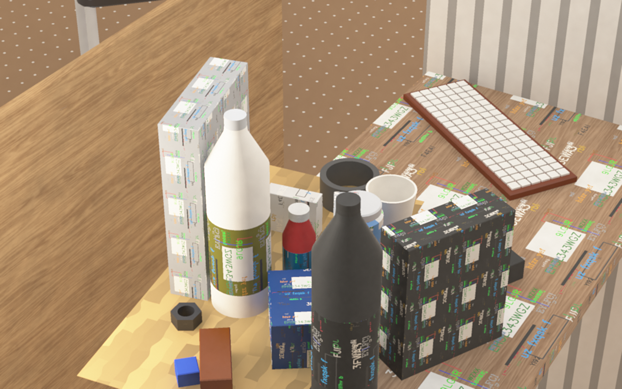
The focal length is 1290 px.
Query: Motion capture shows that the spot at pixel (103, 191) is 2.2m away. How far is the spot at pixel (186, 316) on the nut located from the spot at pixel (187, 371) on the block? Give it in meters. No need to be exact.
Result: It comes to 0.1m.
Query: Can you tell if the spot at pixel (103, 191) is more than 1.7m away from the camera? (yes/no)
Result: yes
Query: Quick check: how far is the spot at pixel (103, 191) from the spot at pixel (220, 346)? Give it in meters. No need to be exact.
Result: I get 0.6m.
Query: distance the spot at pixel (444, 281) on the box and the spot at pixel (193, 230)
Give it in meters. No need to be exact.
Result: I get 0.4m.
